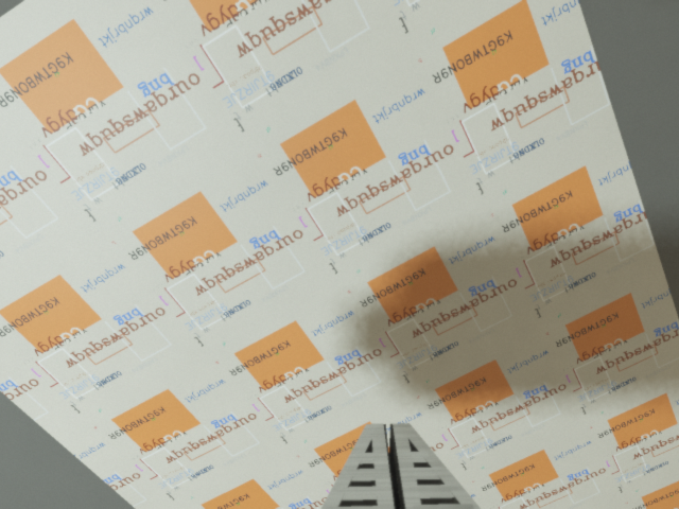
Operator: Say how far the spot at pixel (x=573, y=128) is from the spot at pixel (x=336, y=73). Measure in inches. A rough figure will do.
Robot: 3 in.
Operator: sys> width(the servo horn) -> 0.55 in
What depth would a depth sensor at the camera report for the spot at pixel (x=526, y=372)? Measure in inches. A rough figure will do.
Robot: 7 in.
